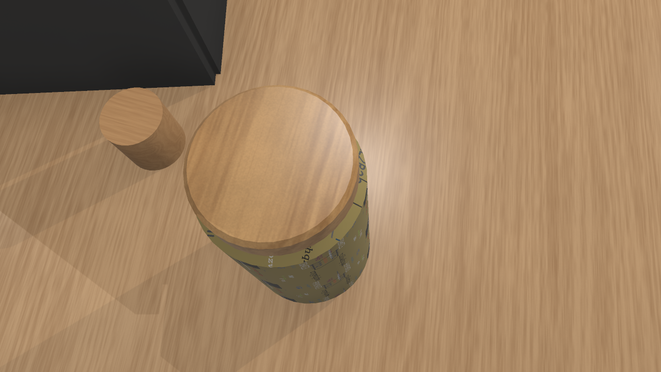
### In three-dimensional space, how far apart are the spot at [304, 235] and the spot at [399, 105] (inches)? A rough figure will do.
Roughly 7 inches.

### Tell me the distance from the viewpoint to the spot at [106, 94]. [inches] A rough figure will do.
Roughly 14 inches.

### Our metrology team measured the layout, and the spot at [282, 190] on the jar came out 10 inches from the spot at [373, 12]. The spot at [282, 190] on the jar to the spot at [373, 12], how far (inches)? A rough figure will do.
10 inches.

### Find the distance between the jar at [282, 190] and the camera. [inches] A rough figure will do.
Roughly 8 inches.

